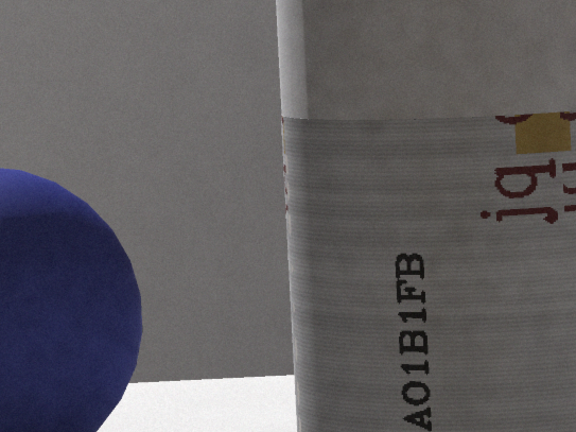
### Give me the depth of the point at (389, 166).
398 mm

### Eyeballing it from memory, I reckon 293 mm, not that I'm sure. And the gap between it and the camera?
398 mm

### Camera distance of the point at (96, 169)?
3530 mm

